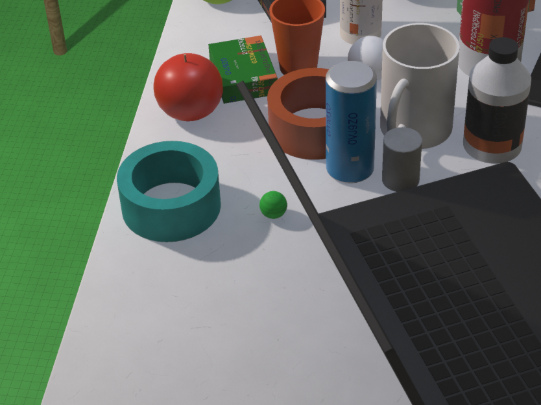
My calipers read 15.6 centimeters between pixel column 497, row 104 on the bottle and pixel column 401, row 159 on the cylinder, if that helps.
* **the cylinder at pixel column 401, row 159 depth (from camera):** 176.3 centimeters
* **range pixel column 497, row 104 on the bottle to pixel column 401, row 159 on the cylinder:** 15.6 centimeters
